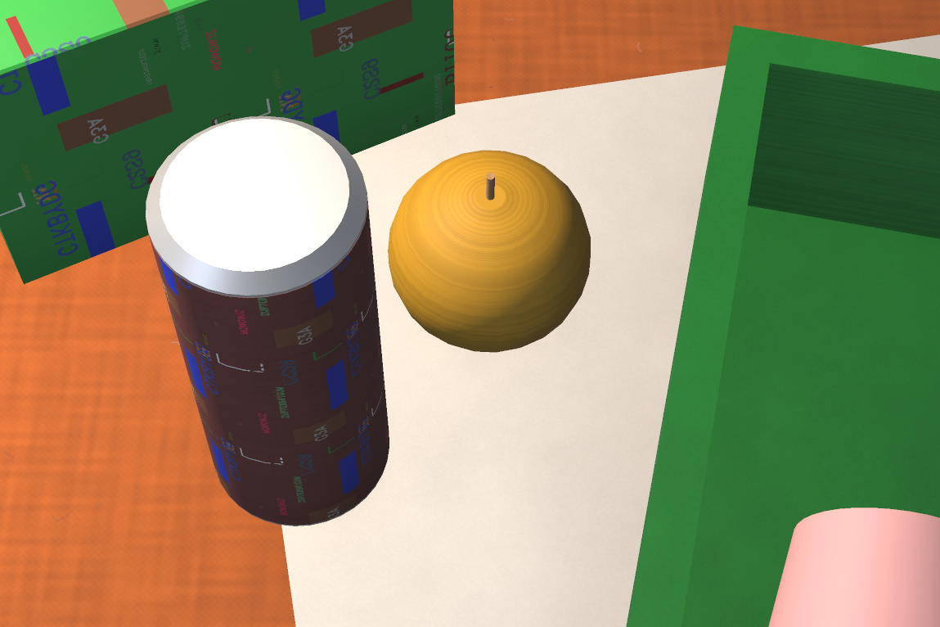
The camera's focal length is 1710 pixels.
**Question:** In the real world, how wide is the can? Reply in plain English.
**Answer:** About 52 millimeters.

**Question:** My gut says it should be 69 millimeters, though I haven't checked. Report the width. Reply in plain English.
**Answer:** I'd put it at 52 millimeters.

